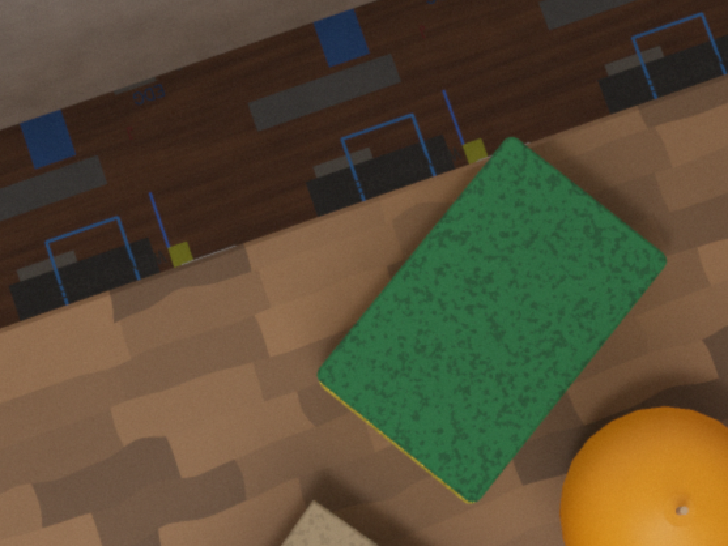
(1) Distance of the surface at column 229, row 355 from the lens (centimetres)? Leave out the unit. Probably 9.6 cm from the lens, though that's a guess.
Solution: 67.7
